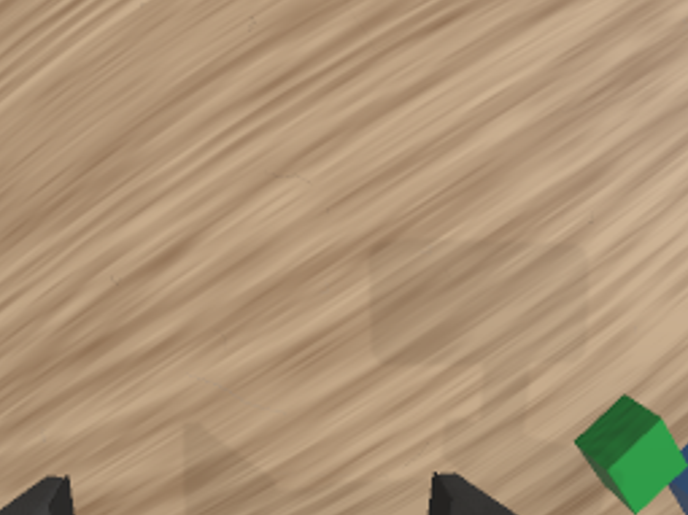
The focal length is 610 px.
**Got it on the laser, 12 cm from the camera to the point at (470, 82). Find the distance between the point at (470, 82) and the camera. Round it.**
12 cm

